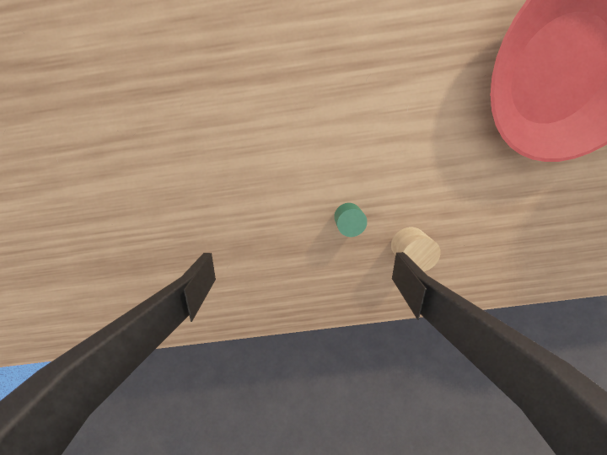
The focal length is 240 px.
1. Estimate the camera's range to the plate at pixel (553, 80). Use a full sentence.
The distance from the camera to the plate at pixel (553, 80) is 0.22 metres.
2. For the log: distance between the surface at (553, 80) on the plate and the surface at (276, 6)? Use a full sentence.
The surface at (553, 80) on the plate and the surface at (276, 6) are 0.26 metres apart.
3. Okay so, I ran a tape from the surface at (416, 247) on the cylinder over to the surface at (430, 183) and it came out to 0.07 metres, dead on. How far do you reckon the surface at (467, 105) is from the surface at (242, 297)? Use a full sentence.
The vector from the surface at (467, 105) to the surface at (242, 297) has a length of 0.32 metres.
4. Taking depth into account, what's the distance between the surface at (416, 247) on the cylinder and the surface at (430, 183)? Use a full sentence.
The distance from the surface at (416, 247) on the cylinder to the surface at (430, 183) is 0.07 metres.
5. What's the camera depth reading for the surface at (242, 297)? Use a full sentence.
In camera coordinates, the surface at (242, 297) has a depth of 0.3 metres.
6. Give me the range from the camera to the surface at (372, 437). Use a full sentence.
The range from the camera to the surface at (372, 437) is 0.4 metres.
